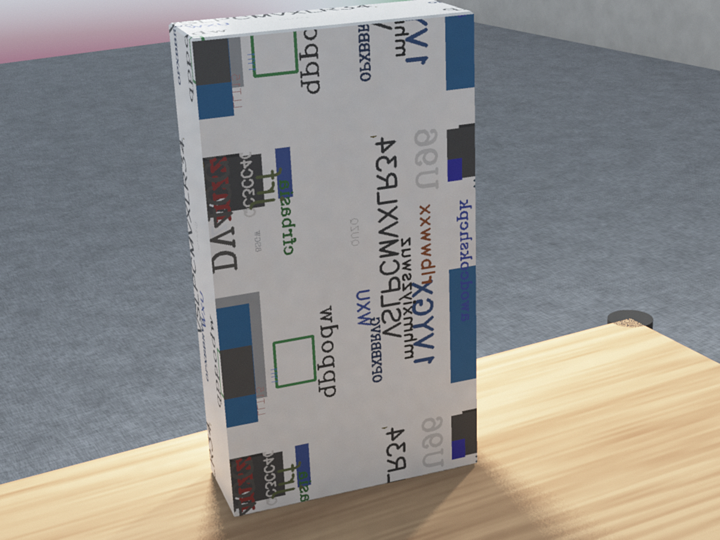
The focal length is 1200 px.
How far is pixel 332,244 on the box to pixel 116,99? approximately 357.6 cm
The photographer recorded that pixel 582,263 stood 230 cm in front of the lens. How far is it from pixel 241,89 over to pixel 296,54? approximately 2 cm
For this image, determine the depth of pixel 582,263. 230 cm
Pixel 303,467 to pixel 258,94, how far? approximately 13.3 cm
